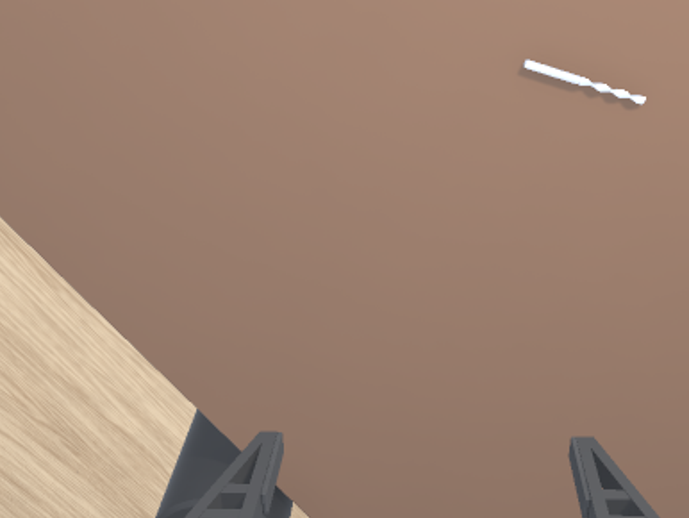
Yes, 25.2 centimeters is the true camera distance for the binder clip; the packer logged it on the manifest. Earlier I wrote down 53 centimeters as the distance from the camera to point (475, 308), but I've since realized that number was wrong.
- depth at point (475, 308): 44.5 centimeters.
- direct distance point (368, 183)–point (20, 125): 18.1 centimeters.
